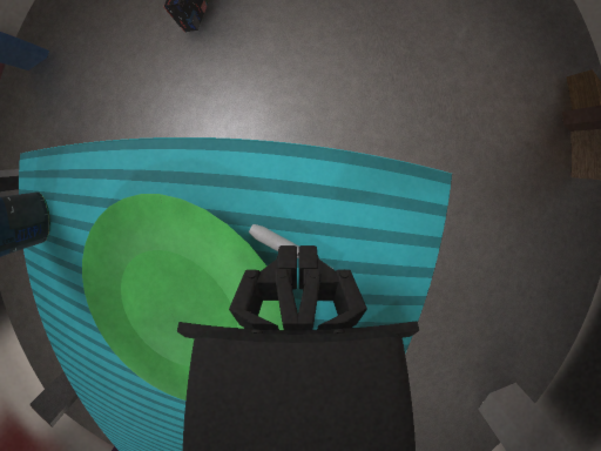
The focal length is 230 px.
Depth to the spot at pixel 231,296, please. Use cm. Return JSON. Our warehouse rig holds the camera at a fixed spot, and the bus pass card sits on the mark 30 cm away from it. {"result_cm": 17.5}
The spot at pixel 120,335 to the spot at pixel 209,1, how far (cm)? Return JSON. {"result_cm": 164.1}
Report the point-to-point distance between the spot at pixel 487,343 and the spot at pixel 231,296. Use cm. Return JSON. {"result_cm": 207.8}
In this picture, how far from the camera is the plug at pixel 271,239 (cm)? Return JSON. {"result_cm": 16.2}
